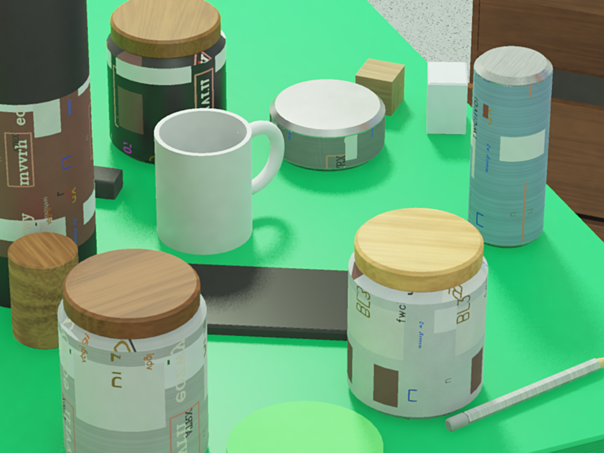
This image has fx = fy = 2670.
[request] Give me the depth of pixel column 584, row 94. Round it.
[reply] about 3.6 m
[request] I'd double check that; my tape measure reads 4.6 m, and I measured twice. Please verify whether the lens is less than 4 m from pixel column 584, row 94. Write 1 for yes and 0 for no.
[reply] 0
